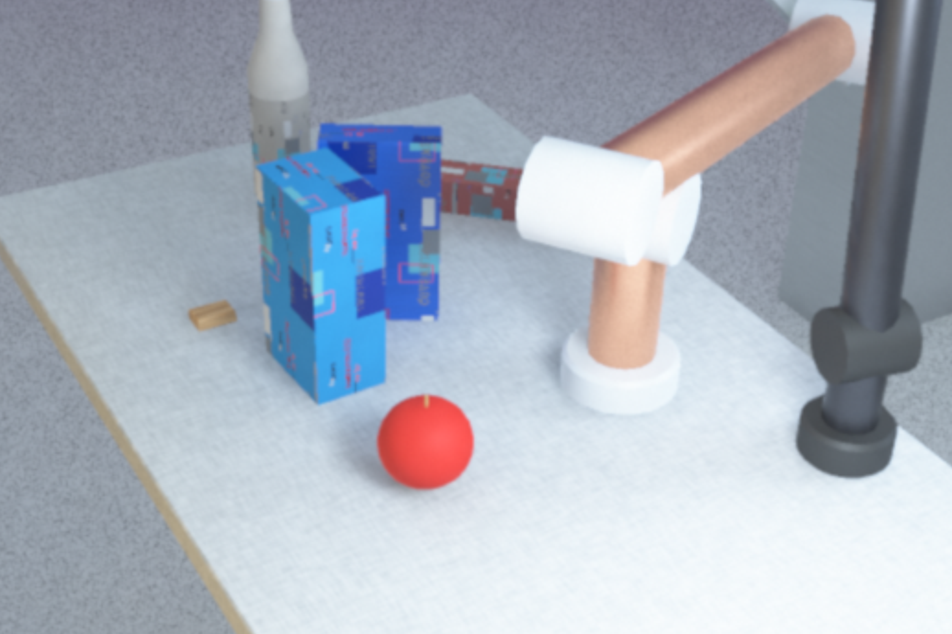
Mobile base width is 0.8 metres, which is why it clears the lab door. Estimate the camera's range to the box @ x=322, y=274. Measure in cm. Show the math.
True span ≈ 20.8 cm
Opposite edges: (317, 152), (332, 399)
Apparent span = sqrt((332 - 317)^2 + (399 - 152)^2) = 247 px
Focal length ≈ 1560 px
Depth = focal length * true span / apparent span = 1560 * 20.8 / 247 = 131.4 cm
